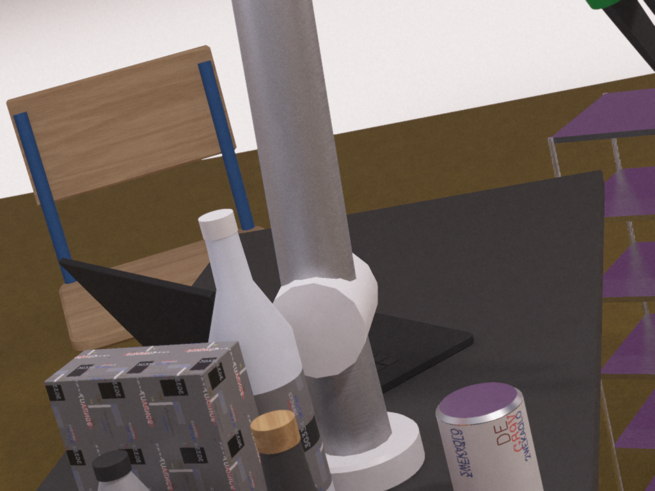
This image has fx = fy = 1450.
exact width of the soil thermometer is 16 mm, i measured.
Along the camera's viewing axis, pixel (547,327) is 1617 mm out.
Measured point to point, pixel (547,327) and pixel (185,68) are 1475 mm apart.
